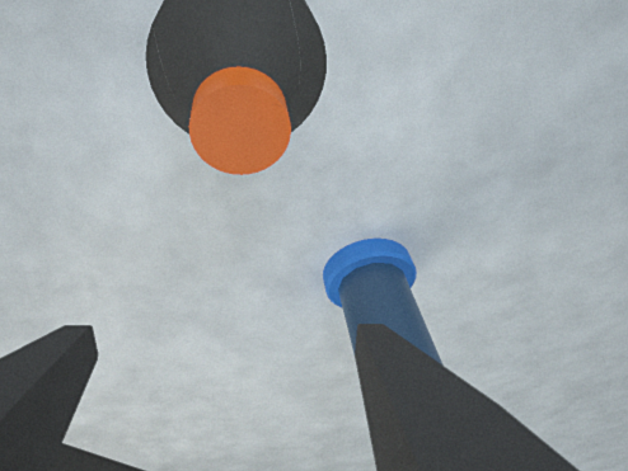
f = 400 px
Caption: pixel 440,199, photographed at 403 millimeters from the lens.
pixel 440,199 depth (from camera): 403 millimeters
